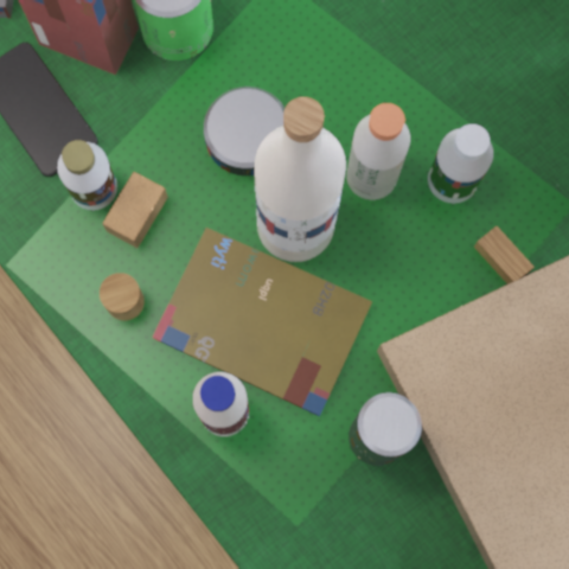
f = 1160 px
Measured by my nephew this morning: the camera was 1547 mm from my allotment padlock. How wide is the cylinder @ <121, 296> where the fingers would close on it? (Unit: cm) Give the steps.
Depth ≈ 110.7 cm
Edges: (106, 307), (138, 286)
Apparent size = √((138 - 106)² + (307 - 286)²) = 38 px
Physical size = depth · apparent size / focal length = 110.7 · 38 / 1160 = 3.6 cm
